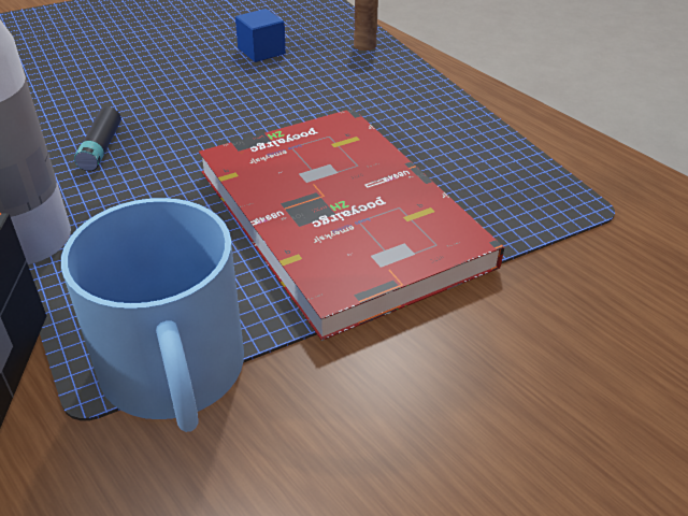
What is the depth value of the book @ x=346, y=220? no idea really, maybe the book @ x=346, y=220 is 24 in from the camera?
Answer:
19.3 in.
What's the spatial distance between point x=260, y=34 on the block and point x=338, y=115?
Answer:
5.8 in.
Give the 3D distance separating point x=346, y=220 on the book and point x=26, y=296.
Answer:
7.9 in.
